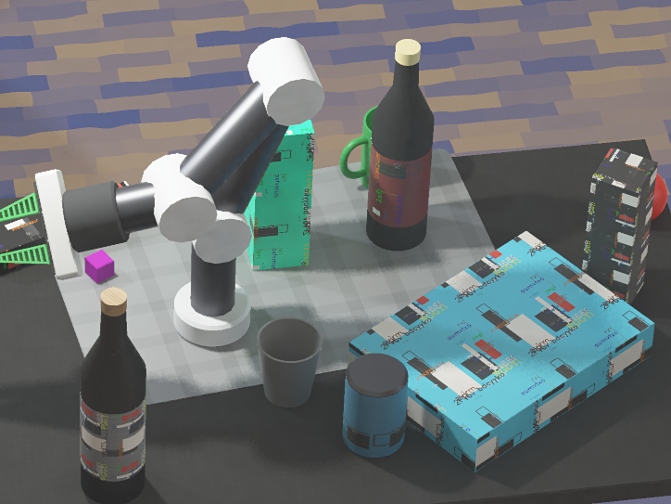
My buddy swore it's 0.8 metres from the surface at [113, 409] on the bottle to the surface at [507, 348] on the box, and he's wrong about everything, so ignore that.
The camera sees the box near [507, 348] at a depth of 5.2 metres.
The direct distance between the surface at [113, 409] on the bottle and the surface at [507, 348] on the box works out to 0.5 metres.
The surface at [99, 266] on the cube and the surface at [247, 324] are 0.2 metres apart.
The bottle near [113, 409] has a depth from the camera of 5 metres.
